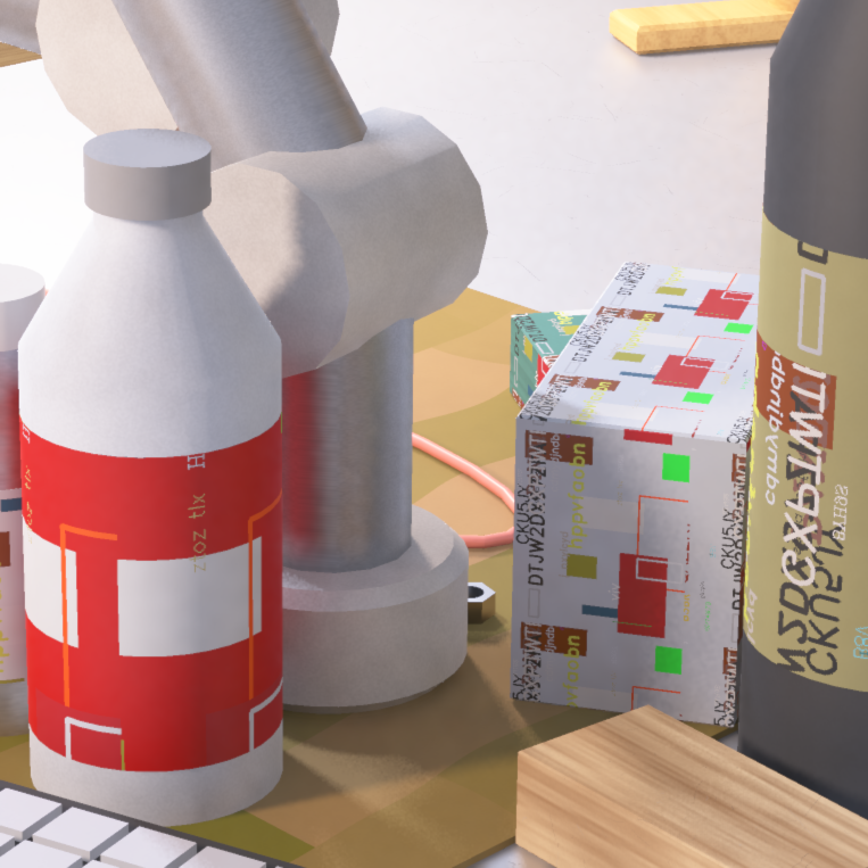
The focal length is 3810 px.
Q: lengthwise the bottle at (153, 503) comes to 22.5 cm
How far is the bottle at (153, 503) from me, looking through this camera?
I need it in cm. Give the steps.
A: Physical size ≈ 22.5 cm (from the question)
Opposite edges: (149, 129), (152, 822)
Size in the image = sqrt((152 - 149)^2 + (822 - 129)^2) = 693 px
Depth = focal length * physical size / size in the image = 3810 * 22.5 / 693 = 123.7 cm
